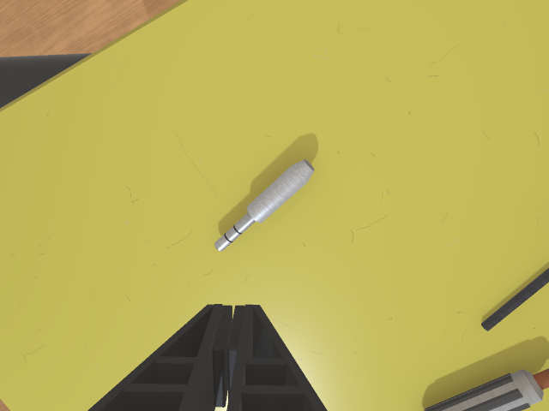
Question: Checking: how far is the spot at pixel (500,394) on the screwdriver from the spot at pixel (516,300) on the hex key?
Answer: 5.6 cm

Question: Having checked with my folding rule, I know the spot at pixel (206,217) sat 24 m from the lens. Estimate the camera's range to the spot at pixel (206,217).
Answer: I think there's been a mix-up: it looks like 23.5 cm, not 24 m.

